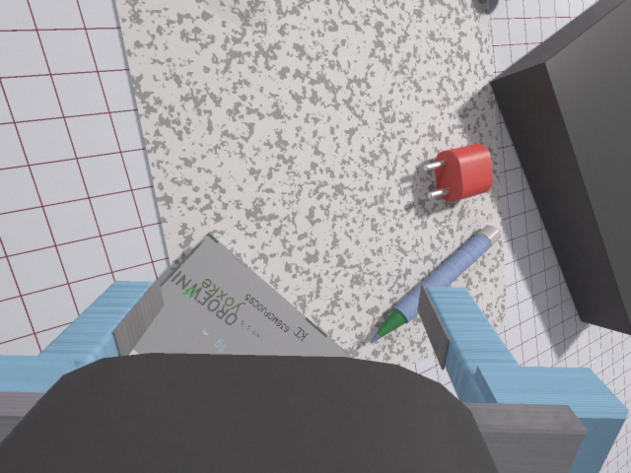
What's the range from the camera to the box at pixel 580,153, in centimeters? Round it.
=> 26 centimeters
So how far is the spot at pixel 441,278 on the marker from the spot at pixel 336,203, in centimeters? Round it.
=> 10 centimeters
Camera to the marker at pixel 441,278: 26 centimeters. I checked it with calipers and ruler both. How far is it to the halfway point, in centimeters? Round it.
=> 13 centimeters
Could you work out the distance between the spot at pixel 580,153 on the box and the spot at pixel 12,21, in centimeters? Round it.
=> 35 centimeters
